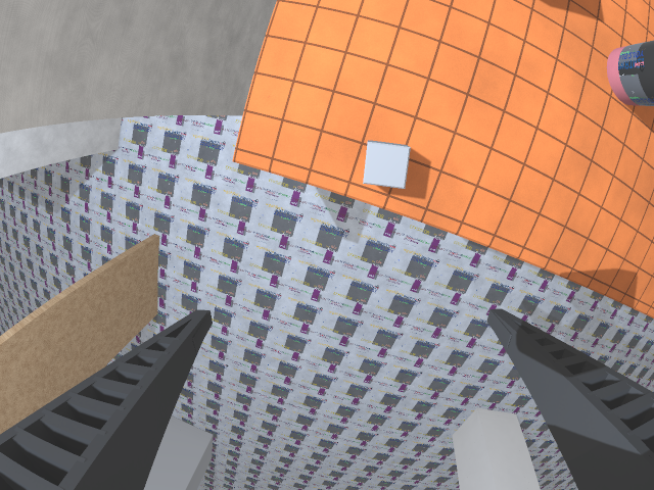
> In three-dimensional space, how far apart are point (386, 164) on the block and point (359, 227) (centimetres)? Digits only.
101.4
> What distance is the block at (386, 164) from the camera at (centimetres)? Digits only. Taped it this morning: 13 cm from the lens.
13
